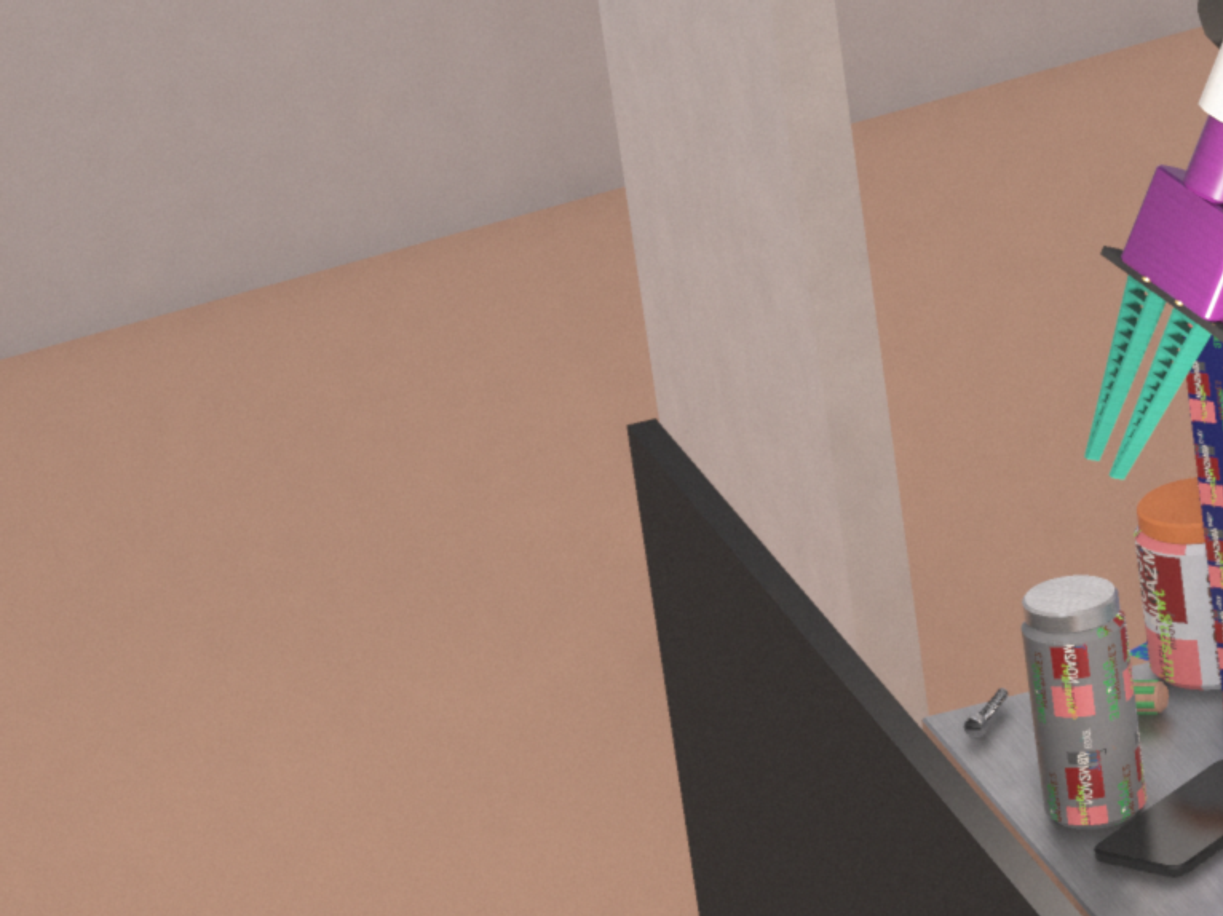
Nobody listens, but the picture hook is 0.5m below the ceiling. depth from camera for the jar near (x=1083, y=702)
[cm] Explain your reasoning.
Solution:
Actual size: about 16.2 cm
Opposite edges: (1067, 576), (1098, 826)
Size in the image = sqrt((1098 - 1067)^2 + (826 - 576)^2) = 252 px
Focal length: about 7400 px
Depth = focal length * actual size / size in the image = 7400 * 16.2 / 252 = 475.7 cm
